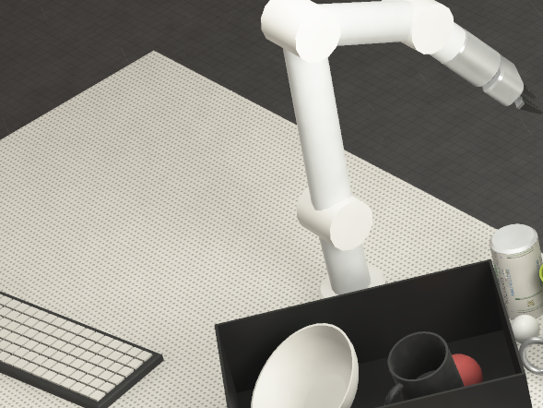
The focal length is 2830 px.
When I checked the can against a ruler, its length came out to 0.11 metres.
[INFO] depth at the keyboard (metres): 3.51
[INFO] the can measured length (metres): 0.11
